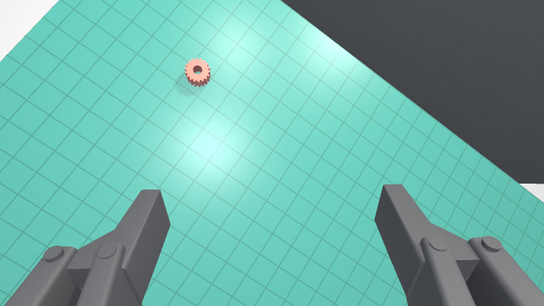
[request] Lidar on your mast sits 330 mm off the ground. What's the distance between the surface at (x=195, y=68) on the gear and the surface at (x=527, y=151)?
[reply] Roughly 1055 mm in a straight line.
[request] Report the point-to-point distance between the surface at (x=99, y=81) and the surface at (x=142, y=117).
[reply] I get 73 mm.
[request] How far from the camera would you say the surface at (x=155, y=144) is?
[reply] Estimated at 396 mm.
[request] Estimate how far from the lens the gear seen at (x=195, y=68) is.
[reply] I'd say 404 mm.
